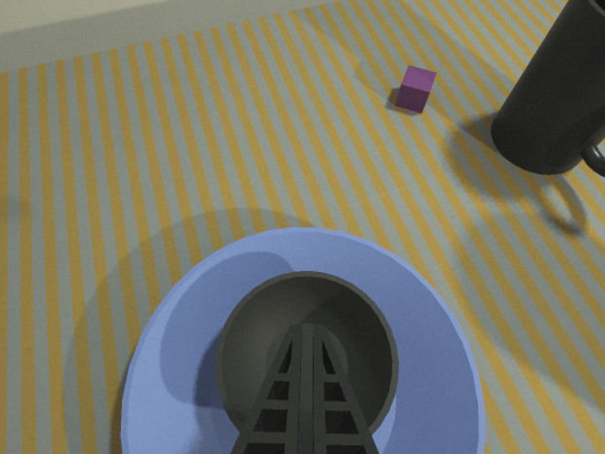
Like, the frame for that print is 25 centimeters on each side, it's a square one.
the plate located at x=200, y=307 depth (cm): 22
